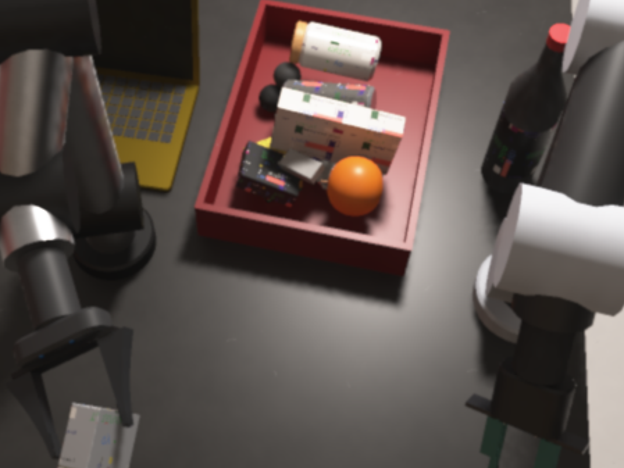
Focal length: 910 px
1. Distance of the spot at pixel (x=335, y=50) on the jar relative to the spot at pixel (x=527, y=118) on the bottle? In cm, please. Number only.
30.4
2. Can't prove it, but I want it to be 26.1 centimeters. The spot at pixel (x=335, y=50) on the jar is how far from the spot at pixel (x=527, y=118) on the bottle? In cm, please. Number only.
30.4
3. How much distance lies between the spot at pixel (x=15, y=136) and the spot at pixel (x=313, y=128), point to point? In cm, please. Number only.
49.9
